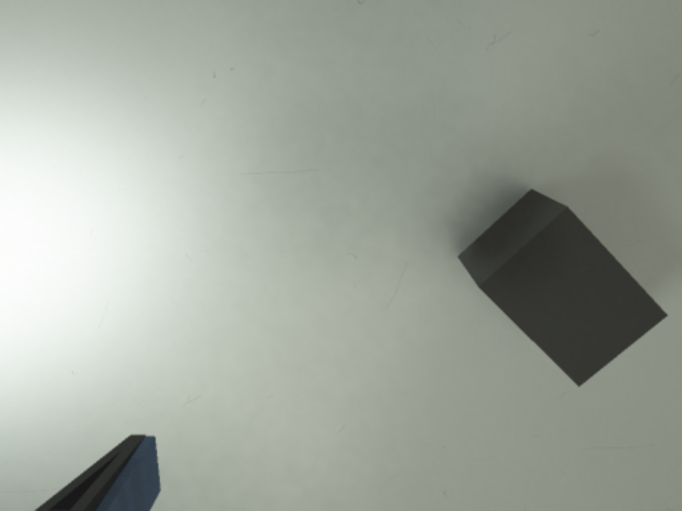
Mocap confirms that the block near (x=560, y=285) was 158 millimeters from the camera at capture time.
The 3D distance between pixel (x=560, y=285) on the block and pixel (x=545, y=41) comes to 75 millimeters.
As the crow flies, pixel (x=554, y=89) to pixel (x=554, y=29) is 18 millimeters.
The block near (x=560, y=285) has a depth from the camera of 158 millimeters.
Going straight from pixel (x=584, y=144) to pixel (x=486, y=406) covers 98 millimeters.
